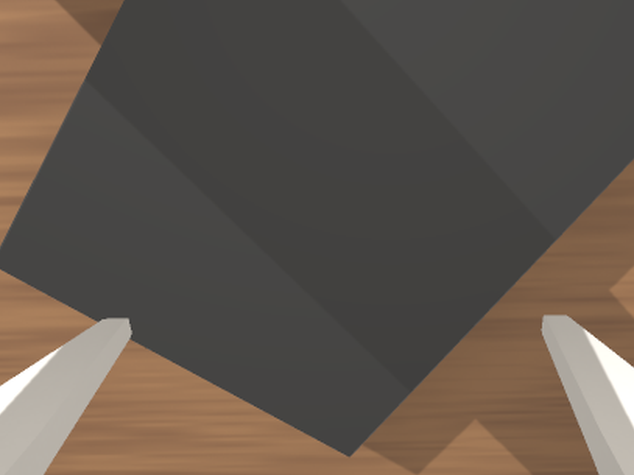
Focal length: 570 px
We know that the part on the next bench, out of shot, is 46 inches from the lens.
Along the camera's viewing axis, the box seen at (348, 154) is 7 inches out.
